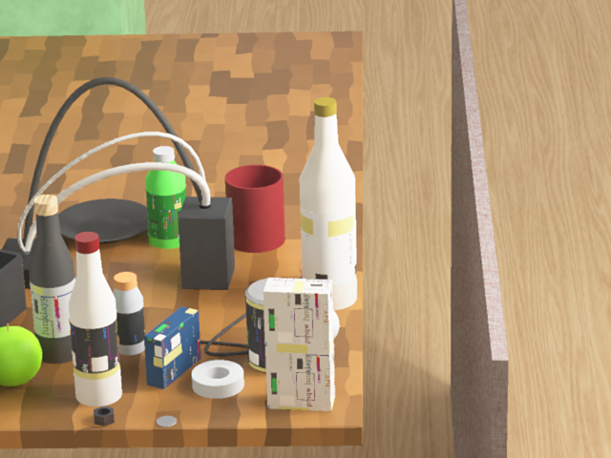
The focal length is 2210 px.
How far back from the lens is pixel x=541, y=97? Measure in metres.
5.75 meters

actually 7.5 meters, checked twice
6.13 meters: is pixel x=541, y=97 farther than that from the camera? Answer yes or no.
yes

